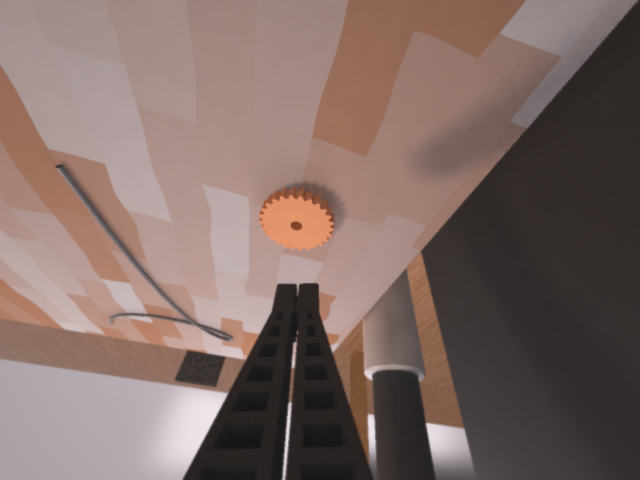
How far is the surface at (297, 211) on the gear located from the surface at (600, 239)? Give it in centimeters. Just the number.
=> 41.9
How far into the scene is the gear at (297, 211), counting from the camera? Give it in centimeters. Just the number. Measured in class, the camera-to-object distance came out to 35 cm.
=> 35
